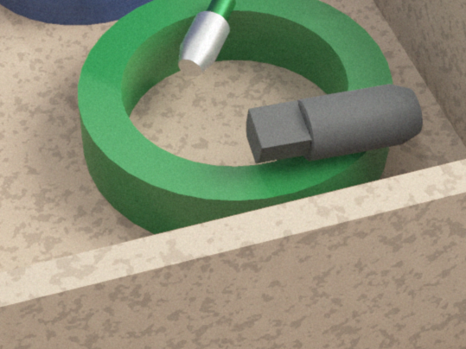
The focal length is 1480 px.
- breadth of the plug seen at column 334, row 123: 19 millimeters
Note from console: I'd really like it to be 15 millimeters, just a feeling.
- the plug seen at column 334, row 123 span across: 19 millimeters
